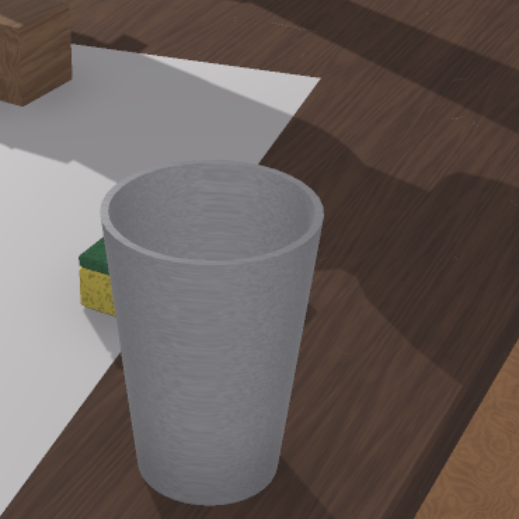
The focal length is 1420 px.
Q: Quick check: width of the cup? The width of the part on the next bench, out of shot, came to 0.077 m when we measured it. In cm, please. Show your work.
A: Depth ≈ 52.0 cm
Opposite edges: (115, 314), (298, 347)
Size in pixels = √((298 − 115)² + (347 − 314)²) = 186 px
Real size = depth × size in pixels / focal length = 52.0 × 186 / 1420 = 6.8 cm
